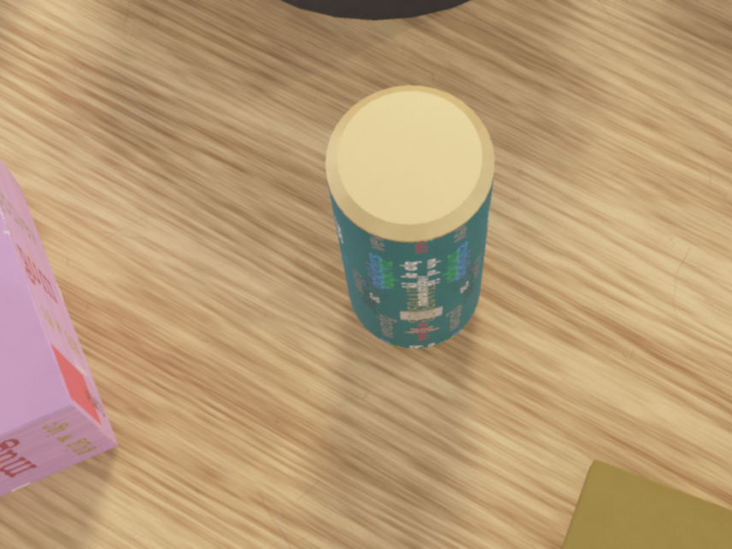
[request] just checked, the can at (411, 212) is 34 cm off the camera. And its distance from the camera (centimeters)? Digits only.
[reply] 34
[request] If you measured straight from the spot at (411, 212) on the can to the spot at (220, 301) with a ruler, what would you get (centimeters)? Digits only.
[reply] 13
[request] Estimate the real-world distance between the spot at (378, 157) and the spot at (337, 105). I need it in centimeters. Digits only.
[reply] 13.3
